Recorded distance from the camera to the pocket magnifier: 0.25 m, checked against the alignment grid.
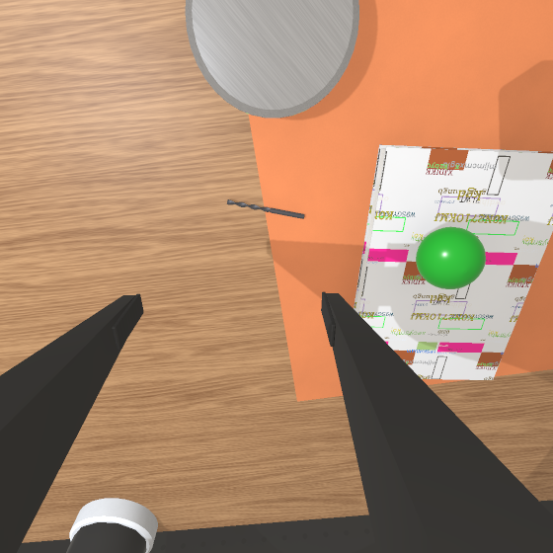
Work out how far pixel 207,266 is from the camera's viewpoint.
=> 0.26 m
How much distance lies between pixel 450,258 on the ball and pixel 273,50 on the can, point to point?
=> 0.15 m
